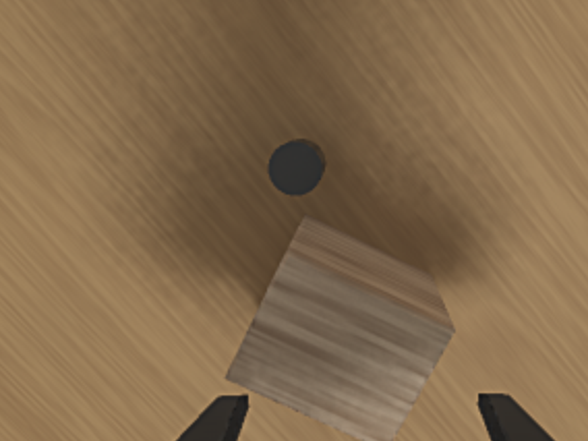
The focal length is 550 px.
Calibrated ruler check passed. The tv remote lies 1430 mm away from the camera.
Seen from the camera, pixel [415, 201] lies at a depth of 200 mm.
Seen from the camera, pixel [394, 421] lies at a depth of 157 mm.
